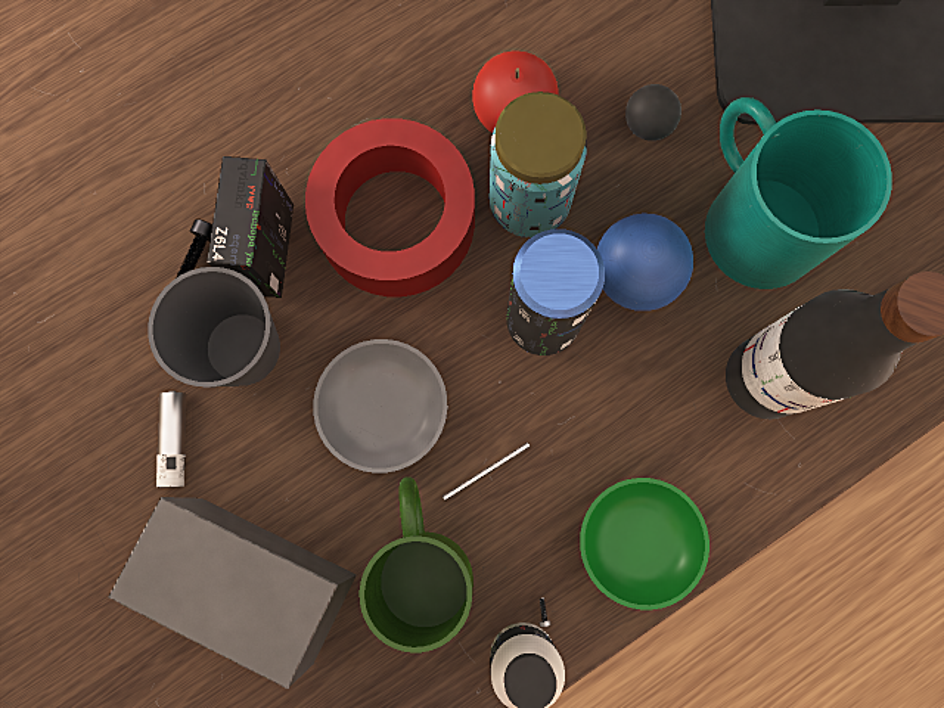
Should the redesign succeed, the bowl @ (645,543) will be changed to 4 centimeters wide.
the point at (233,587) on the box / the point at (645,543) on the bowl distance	27.2 centimeters.
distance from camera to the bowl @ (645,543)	60.7 centimeters.
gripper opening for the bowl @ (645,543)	8.5 centimeters.
